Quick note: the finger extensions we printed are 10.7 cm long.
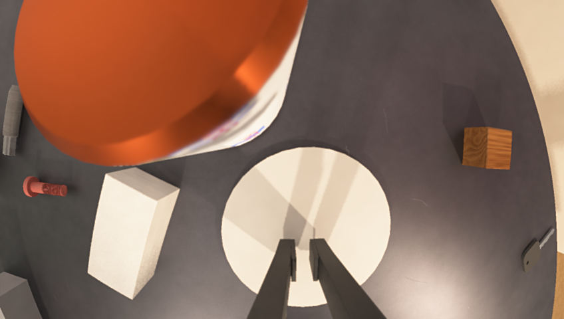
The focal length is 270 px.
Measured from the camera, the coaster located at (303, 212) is 14.9 cm away.
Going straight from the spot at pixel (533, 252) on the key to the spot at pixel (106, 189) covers 33.4 cm.
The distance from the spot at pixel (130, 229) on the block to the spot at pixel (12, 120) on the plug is 14.7 cm.
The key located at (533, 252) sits 16.1 cm from the camera.
